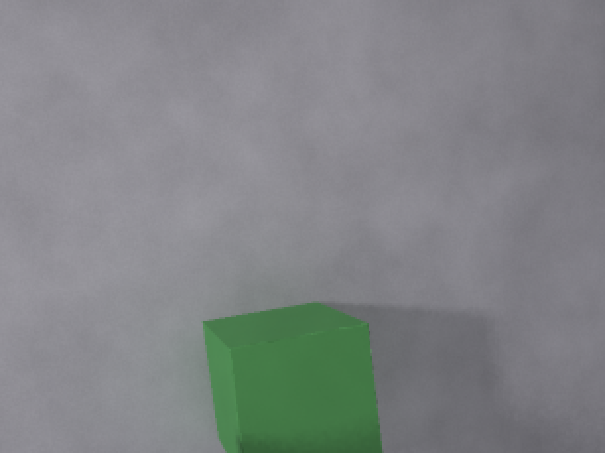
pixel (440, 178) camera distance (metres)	0.25
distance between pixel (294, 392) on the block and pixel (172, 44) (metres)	0.12
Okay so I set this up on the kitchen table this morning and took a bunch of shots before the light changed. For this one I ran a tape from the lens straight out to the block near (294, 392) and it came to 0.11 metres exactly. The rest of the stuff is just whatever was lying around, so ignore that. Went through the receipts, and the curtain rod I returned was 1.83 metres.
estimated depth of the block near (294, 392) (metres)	0.11
